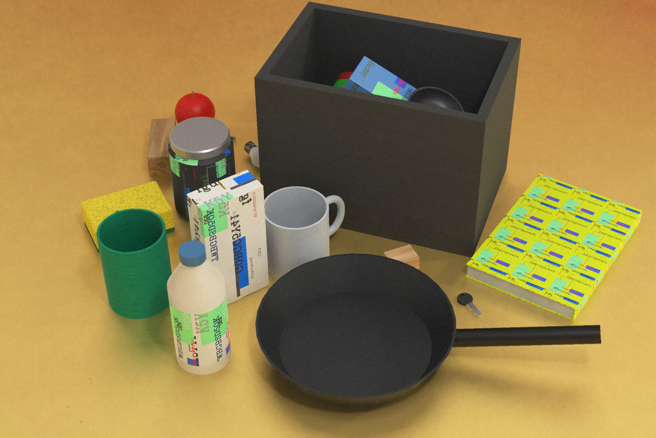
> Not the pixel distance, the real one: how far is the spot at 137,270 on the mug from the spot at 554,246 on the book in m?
They're about 0.54 meters apart.
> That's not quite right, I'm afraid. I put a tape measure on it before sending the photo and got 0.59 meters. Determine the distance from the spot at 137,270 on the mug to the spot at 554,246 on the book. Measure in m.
You said it's 0.59 meters.
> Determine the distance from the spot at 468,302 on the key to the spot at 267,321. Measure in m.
I get 0.28 meters.
